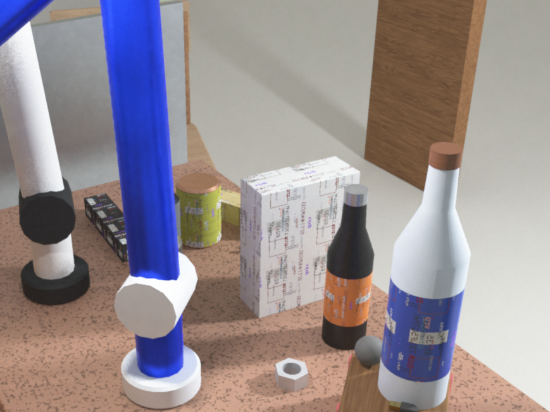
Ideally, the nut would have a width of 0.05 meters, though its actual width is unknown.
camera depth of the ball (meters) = 0.94
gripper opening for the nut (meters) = 0.04
